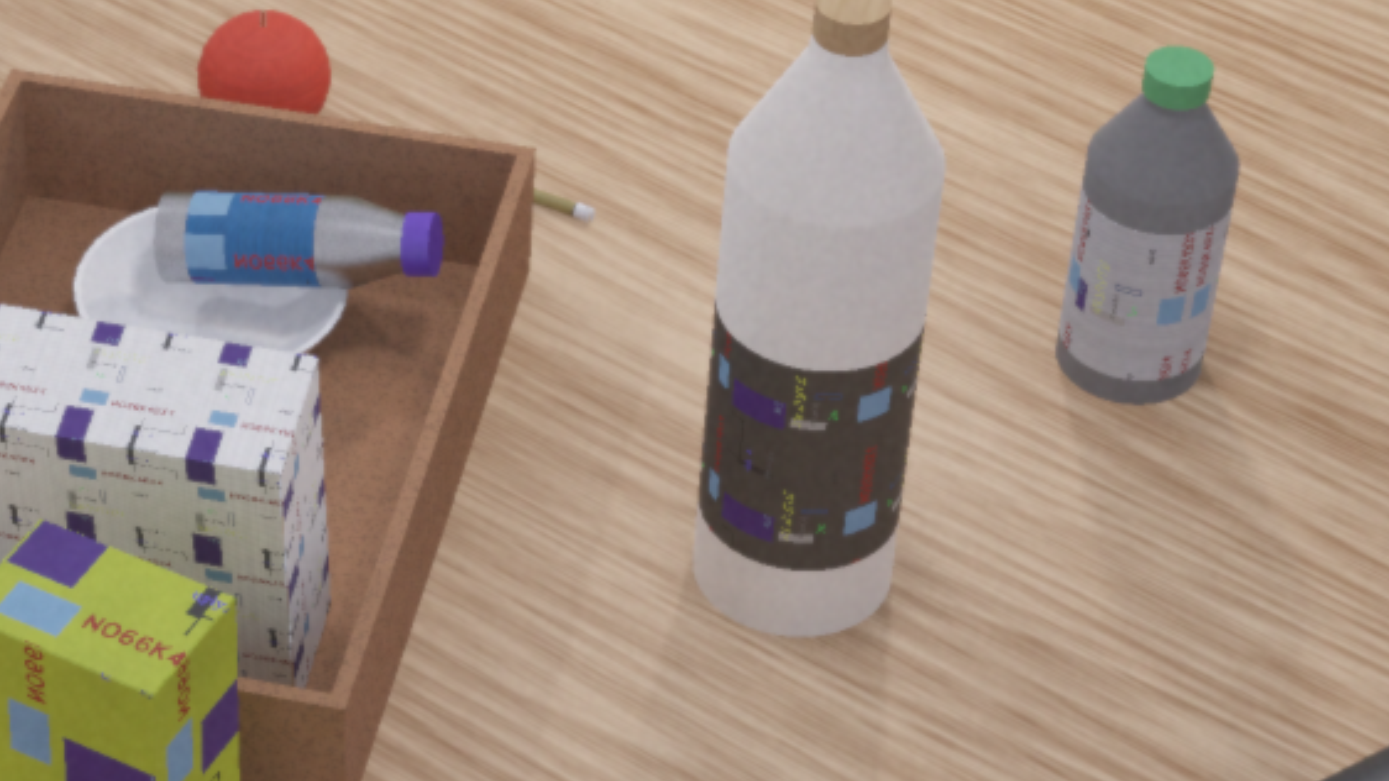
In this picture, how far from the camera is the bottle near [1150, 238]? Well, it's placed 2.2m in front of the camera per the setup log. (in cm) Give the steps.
Distance from the camera = 220.0 cm (from the question)
No estimate is needed, so the answer is 220.0 cm.
